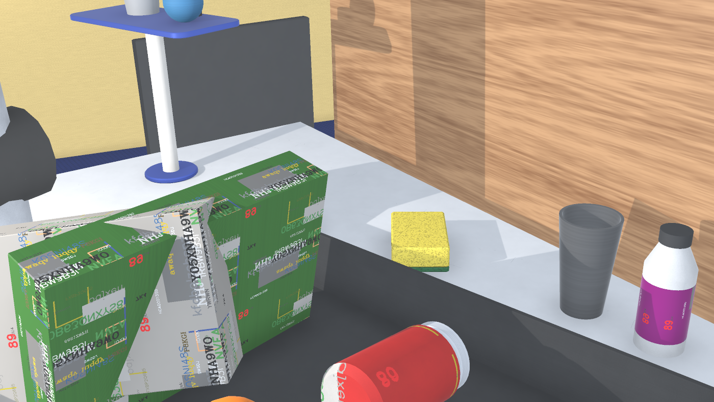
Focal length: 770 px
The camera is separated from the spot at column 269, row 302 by 77 cm.
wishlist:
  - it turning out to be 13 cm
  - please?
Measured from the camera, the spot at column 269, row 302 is 77 cm away.
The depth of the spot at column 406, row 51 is 130 cm.
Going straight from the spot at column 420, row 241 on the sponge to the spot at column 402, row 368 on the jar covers 35 cm.
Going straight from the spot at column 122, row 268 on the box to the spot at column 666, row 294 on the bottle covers 50 cm.
